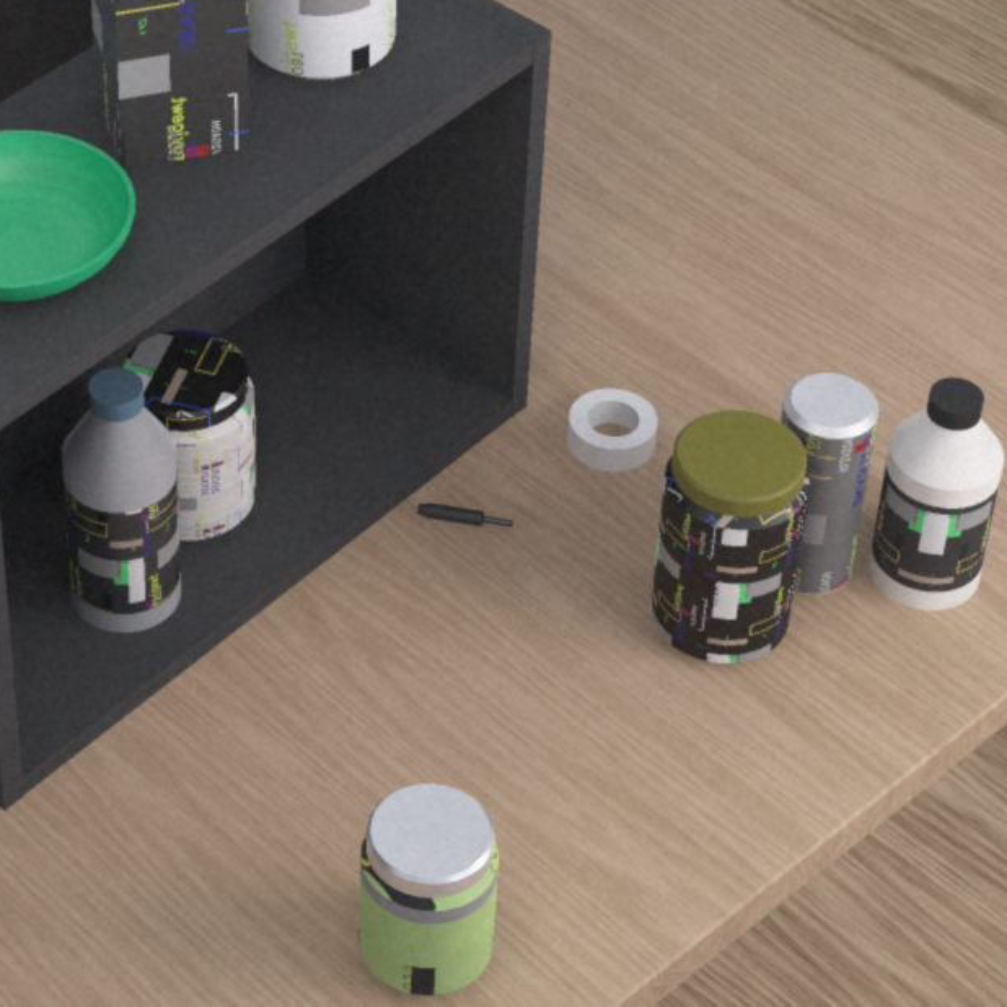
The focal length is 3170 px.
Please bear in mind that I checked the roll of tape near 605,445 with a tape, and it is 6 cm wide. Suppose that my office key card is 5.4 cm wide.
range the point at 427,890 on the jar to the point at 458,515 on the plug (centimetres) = 41
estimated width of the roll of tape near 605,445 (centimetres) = 6
